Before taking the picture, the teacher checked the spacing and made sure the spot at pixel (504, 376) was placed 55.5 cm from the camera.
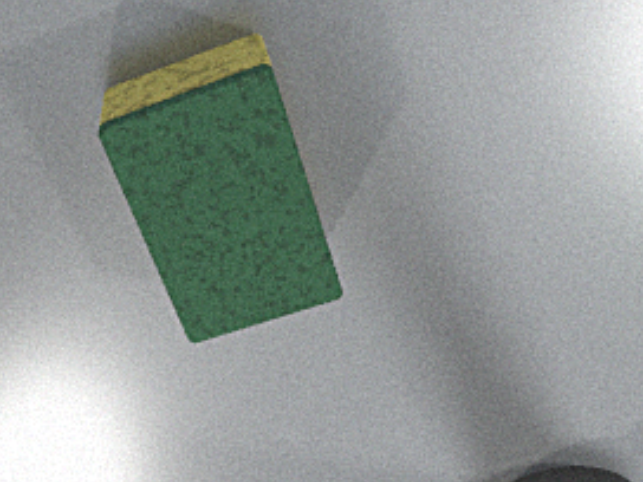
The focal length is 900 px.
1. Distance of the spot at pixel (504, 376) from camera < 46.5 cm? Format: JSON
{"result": false}
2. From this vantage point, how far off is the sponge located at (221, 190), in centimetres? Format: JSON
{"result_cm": 41}
